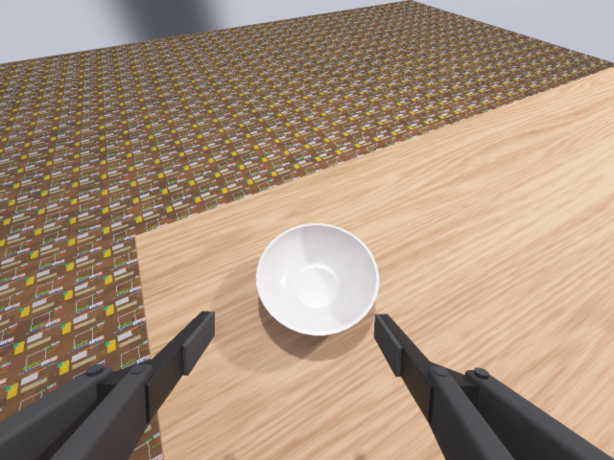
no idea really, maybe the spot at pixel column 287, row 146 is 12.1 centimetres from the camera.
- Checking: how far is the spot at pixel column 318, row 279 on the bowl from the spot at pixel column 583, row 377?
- Looks like 31.4 centimetres.
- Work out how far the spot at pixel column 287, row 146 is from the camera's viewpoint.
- 191.5 centimetres.
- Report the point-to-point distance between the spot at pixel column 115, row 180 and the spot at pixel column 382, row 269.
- Approximately 198 centimetres.
